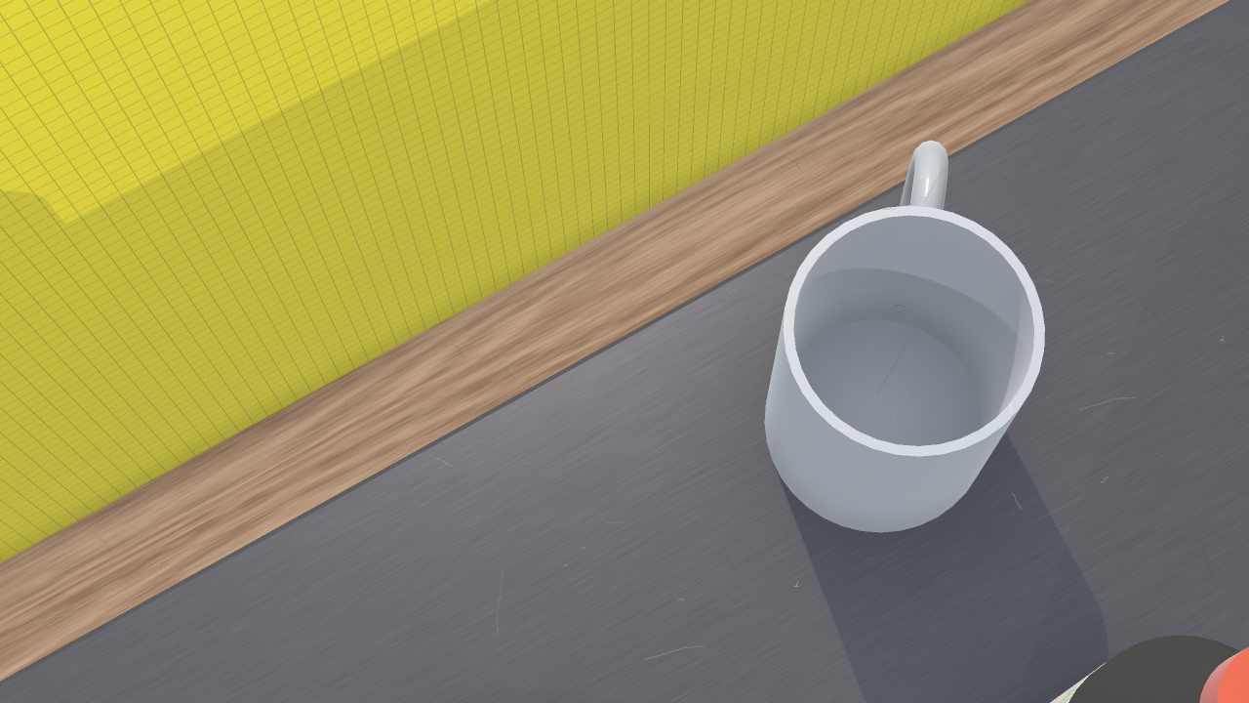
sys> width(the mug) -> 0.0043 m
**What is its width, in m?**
Roughly 0.078 m. The 0.0043 m figure must have the wrong number or unit.

